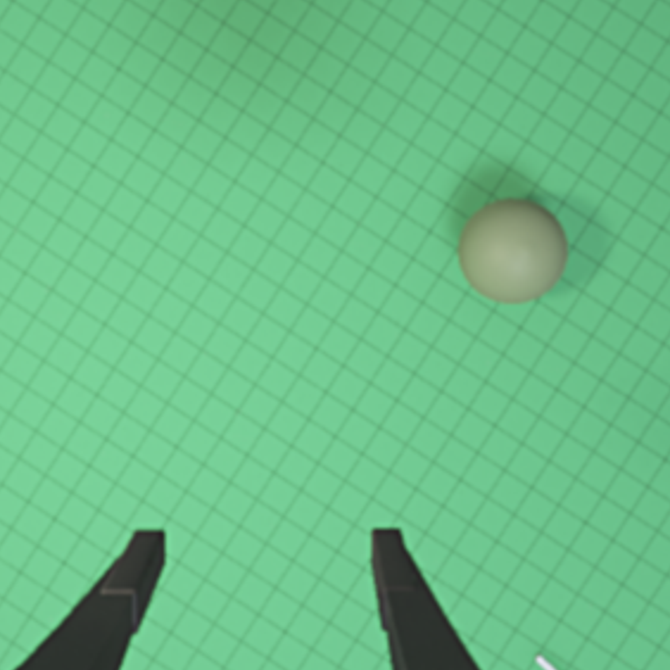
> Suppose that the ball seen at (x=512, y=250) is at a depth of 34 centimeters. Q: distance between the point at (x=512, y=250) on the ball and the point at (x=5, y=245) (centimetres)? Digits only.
32.9
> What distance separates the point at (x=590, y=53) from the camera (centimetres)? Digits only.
39
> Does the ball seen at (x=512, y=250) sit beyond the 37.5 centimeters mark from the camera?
no
